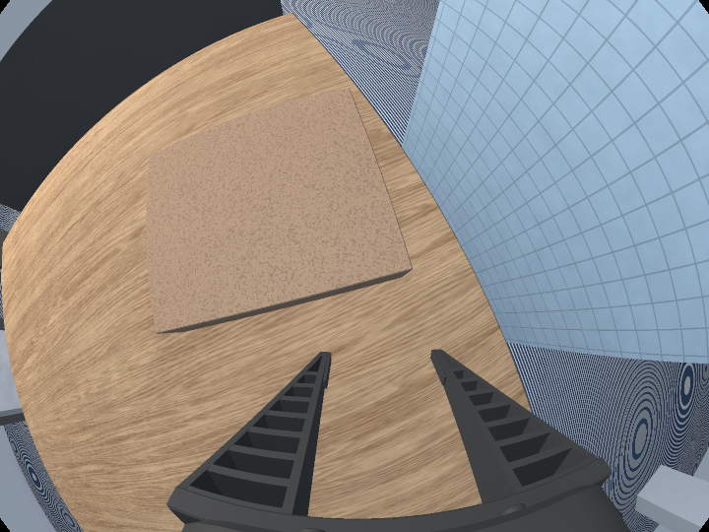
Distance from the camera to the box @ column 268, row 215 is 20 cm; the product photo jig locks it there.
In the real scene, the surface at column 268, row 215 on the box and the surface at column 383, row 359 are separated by 15.5 cm, point to point.
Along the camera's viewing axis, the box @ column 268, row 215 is 20 cm out.
